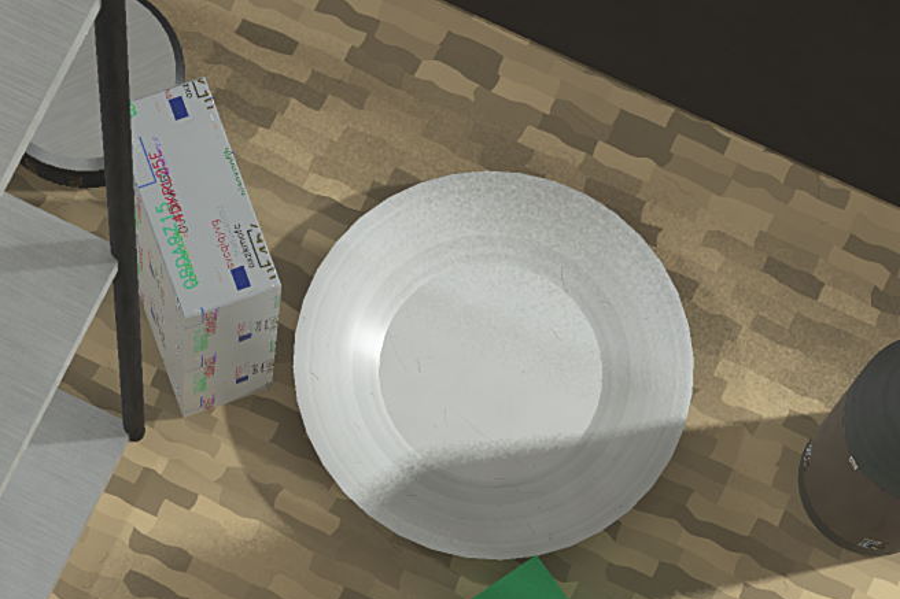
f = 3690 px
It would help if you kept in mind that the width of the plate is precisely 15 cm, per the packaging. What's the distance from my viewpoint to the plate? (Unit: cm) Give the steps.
Actual size = 15.0 cm (from the question)
Edge pixels: (294, 365), (692, 365)
Size in pixels = 692 − 294 = 398 px
Depth = focal length × actual size / size in pixels = 3690 × 15.0 / 398 = 139.1 cm
